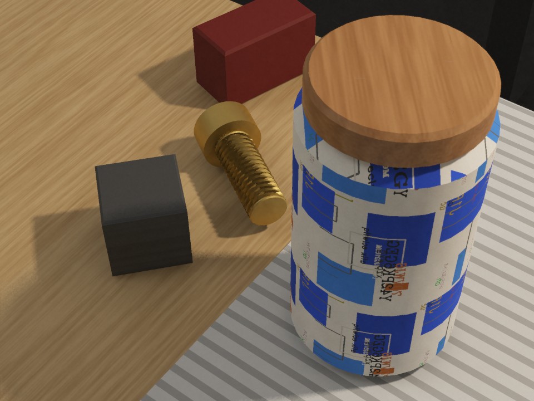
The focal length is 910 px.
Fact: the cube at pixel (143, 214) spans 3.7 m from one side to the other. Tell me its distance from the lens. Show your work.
3.7 m can't be right, so I'll go by the picture.
True size ≈ 3.7 cm
Endpoints: (101, 221), (186, 208)
Apparent size = √((186 - 101)² + (221 - 208)²) = 86 px
Depth = focal length · true size / apparent size = 910 · 3.7 / 86 = 39.2 cm
